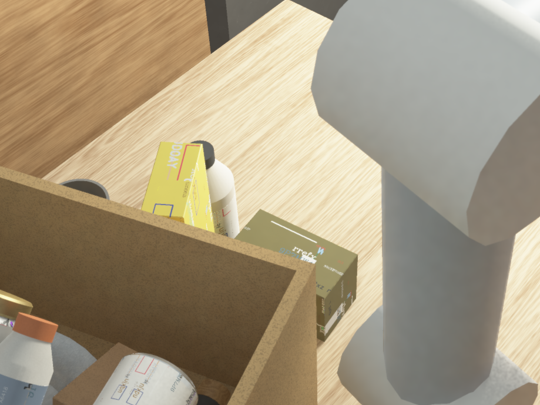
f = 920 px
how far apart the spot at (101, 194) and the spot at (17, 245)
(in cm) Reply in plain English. The distance is about 12.7 centimetres.
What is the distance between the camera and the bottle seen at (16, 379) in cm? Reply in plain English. About 64.7 centimetres from the camera.
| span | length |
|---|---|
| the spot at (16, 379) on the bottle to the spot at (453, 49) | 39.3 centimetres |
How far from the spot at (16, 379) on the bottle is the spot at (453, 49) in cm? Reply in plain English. No need to estimate: it's 39.3 centimetres.
